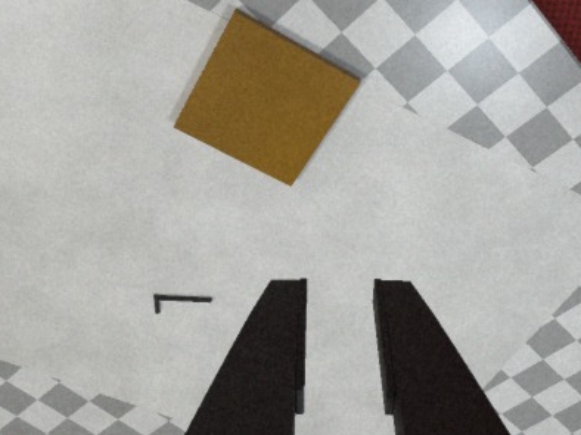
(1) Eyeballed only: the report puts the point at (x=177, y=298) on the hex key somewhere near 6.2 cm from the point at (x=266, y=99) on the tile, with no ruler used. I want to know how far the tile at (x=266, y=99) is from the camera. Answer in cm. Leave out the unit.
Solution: 39.5
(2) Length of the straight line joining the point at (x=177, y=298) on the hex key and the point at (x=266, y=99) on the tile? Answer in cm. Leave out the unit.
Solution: 18.3
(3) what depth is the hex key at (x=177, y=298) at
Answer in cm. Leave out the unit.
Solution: 49.6
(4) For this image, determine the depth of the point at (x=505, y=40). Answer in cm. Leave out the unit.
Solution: 37.6
